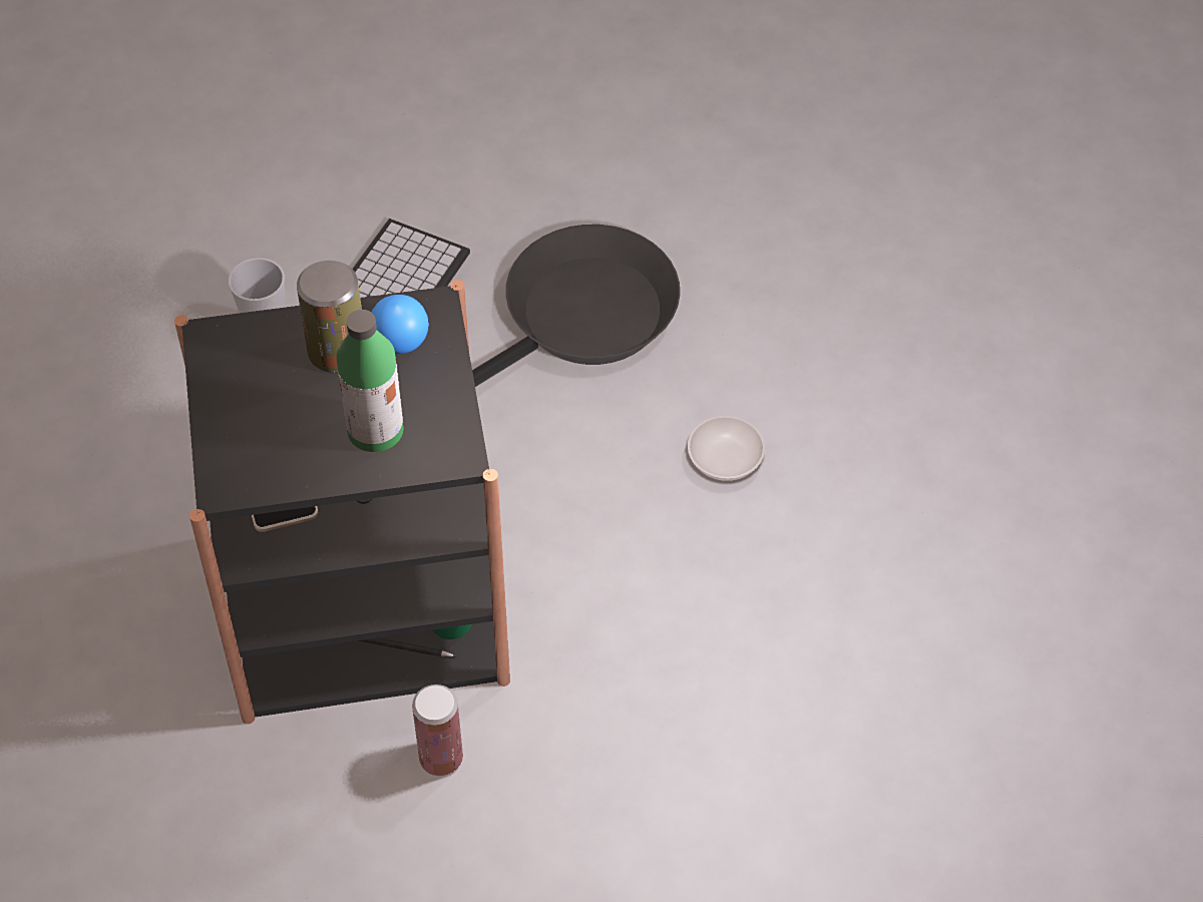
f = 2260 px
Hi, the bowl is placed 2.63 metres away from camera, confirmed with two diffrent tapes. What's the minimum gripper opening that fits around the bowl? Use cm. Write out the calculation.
Distance from the camera = 263.0 cm, as given
Edge pixels: (688, 448), (764, 448)
Size in pixels = 764 - 688 = 76 px
Physical size = distance from the camera * size in pixels / focal length = 263.0 * 76 / 2260 = 8.8 cm
